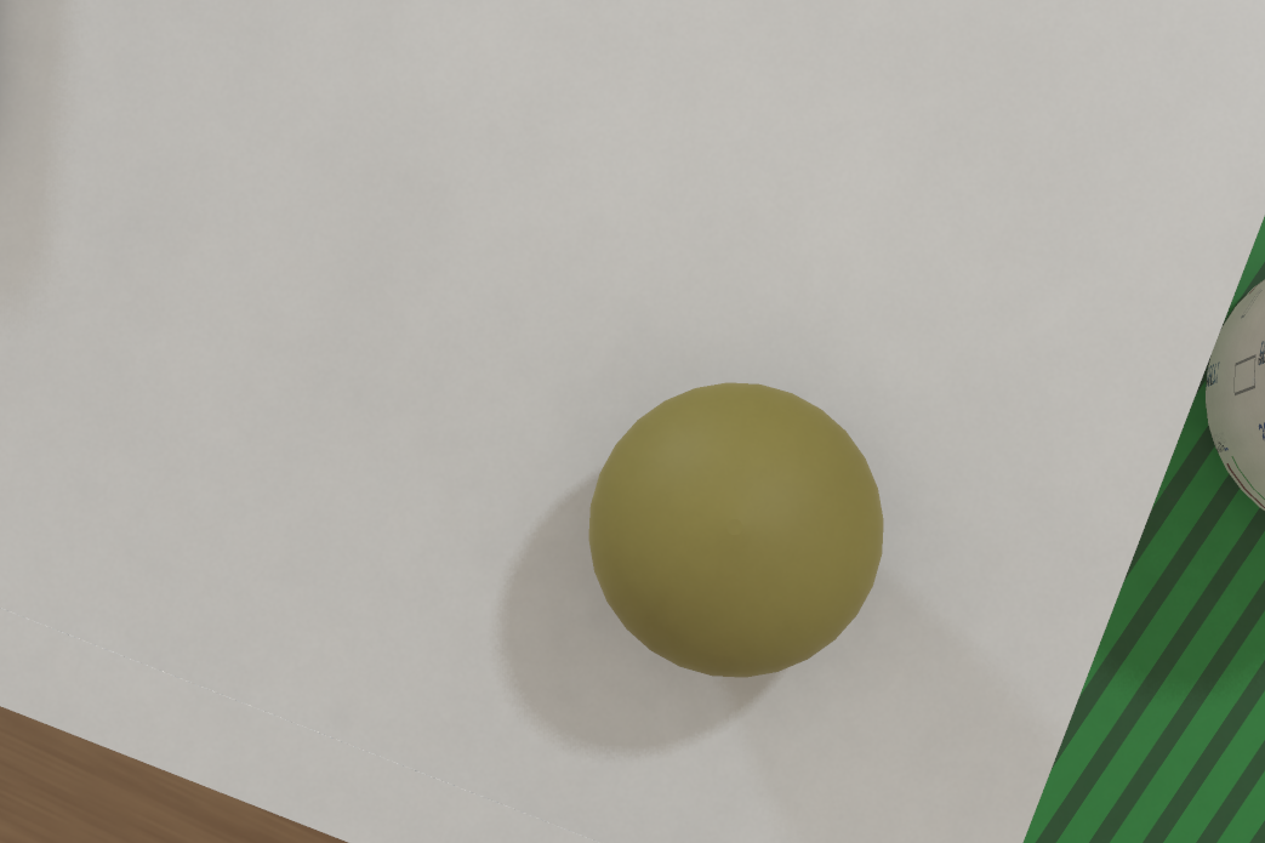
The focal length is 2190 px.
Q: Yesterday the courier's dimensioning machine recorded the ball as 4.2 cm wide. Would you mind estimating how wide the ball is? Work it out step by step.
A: Actual size ≈ 4.2 cm (as stated)
There's nothing to calculate: the width is 4.2 cm.
